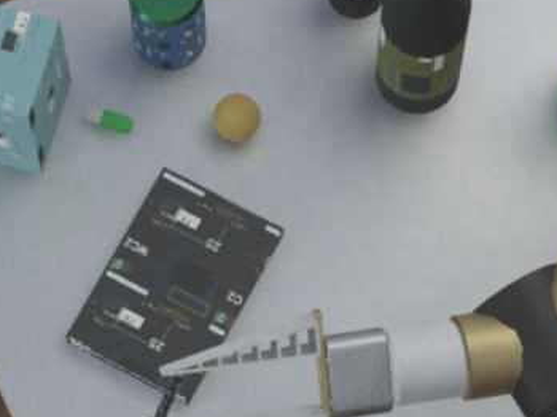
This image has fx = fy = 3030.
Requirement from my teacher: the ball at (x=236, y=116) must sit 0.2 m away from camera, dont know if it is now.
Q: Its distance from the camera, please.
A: 2.69 m
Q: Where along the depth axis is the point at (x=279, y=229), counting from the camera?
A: 2.68 m
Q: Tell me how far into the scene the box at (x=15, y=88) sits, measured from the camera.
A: 2.57 m
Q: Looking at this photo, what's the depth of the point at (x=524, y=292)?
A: 2.34 m
